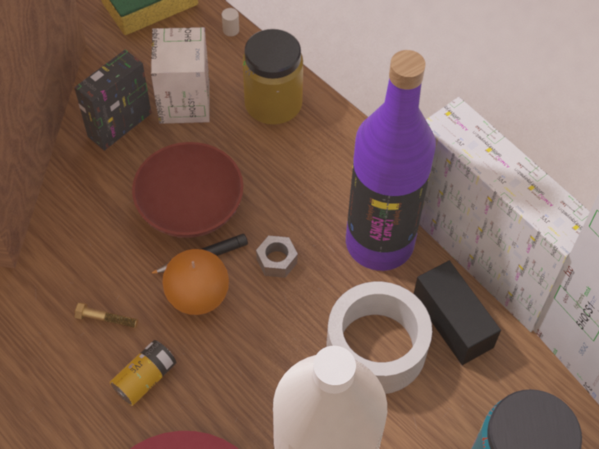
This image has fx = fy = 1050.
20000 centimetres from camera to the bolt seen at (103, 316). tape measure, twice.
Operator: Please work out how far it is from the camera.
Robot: Roughly 109 centimetres. The 20000 centimetres figure must have the wrong number or unit.
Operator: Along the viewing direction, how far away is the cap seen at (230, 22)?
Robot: 128 centimetres.
